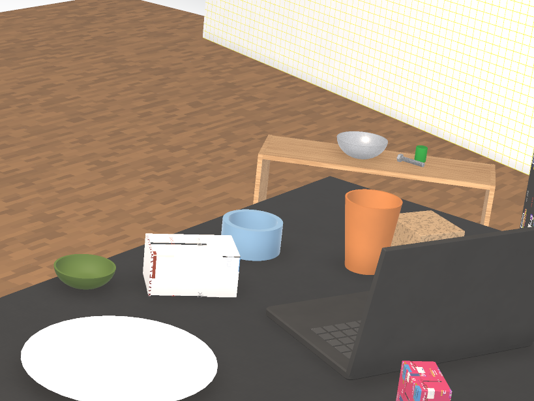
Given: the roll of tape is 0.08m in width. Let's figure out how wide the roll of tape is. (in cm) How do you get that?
Actual size = 8.0 cm (as stated)
There's nothing to calculate: the width is 8.0 cm.
